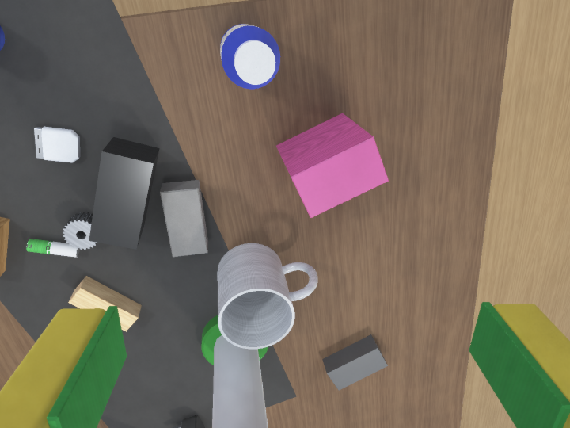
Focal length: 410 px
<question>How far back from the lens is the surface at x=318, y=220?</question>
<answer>19.6 in</answer>
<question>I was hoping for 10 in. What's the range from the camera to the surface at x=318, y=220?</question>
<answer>19.6 in</answer>
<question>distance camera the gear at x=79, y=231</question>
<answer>17.1 in</answer>
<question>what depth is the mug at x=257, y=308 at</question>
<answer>19.9 in</answer>
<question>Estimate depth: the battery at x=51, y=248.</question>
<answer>17.5 in</answer>
